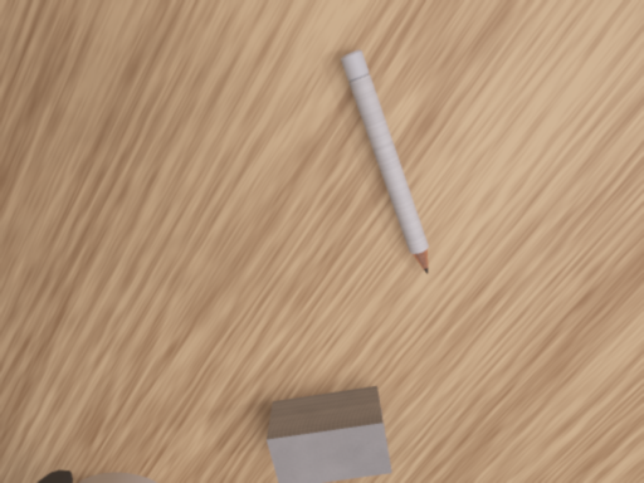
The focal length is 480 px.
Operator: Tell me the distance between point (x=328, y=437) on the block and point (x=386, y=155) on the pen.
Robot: 15.5 centimetres.
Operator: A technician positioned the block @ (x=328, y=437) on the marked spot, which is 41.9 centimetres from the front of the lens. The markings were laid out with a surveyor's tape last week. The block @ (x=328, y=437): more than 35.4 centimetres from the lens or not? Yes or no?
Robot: Yes.
